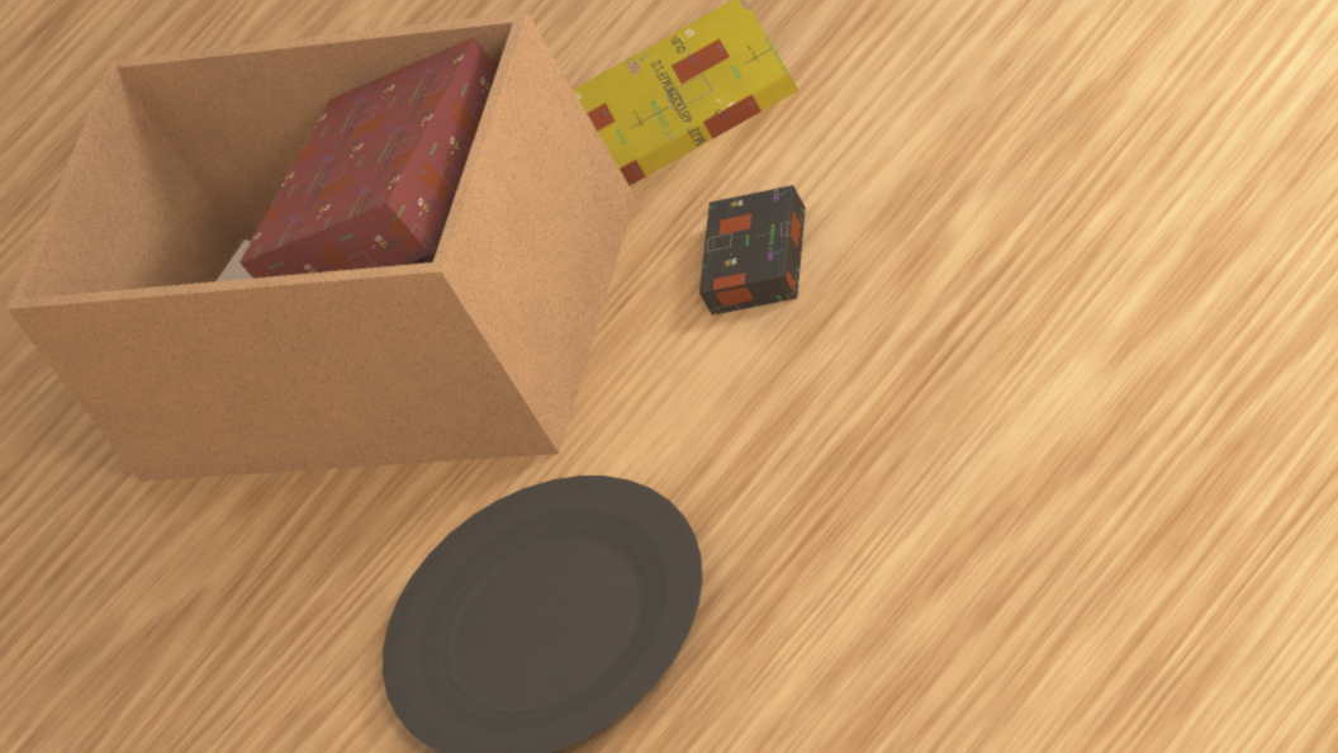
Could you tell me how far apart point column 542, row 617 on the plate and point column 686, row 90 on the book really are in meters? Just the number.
0.51
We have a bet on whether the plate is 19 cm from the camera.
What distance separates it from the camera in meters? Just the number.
2.96
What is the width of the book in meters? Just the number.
0.16
